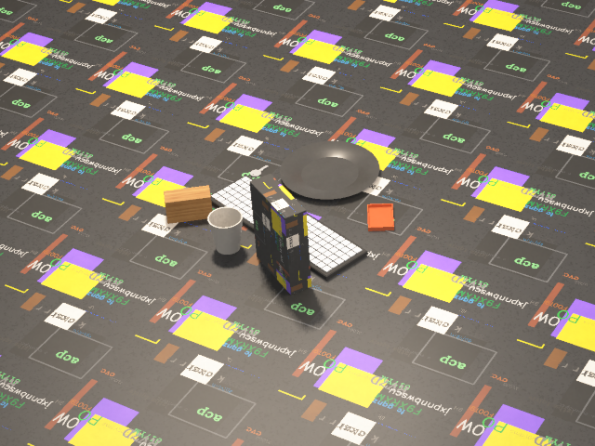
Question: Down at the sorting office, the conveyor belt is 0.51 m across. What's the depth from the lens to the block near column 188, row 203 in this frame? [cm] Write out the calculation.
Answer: True size ≈ 10.6 cm
Opposite edges: (166, 207), (210, 201)
Size in the image = √((210 - 166)² + (207 - 201)²) = 44 px
Focal length ≈ 1530 px
Distance from the camera = focal length × true size / size in the image = 1530 × 10.6 / 44 = 368.6 cm
